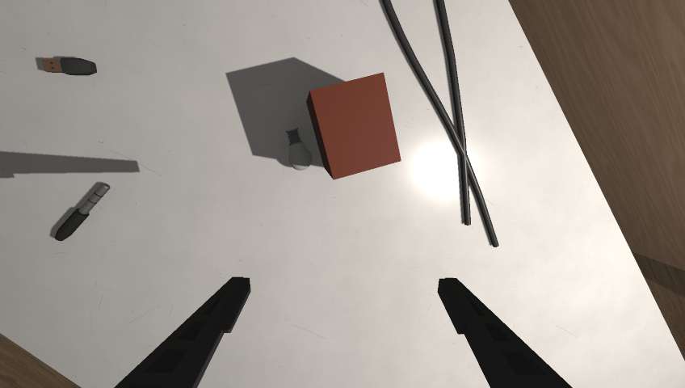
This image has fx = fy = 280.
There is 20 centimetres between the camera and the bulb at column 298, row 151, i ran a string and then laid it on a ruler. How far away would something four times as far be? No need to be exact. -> 80 centimetres
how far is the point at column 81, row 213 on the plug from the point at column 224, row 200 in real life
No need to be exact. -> around 9 centimetres
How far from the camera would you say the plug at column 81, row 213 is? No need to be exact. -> around 19 centimetres
